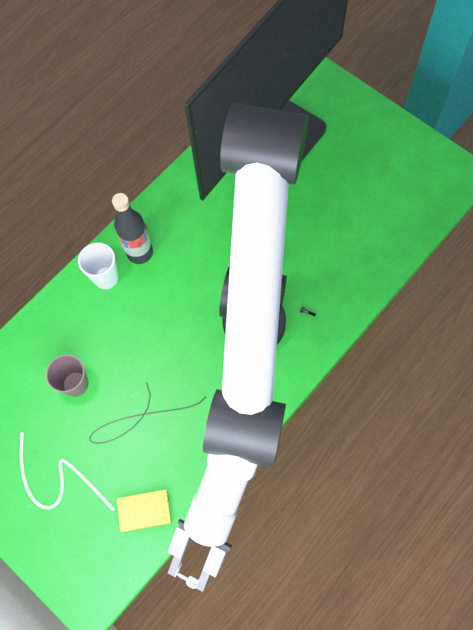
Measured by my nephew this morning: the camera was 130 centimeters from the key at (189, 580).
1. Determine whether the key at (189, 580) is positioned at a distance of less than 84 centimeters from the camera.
No.
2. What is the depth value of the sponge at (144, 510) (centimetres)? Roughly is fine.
About 150 centimeters.
